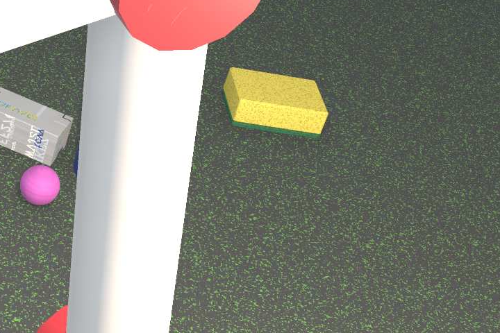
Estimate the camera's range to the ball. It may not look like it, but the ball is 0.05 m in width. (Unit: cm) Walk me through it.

Real span = 5.0 cm (as stated)
Edges: (20, 185), (59, 185)
Span in the image = 59 - 20 = 39 px
Focal length ≈ 1350 px
Distance = focal length * real span / span in the image = 1350 * 5.0 / 39 = 173.1 cm
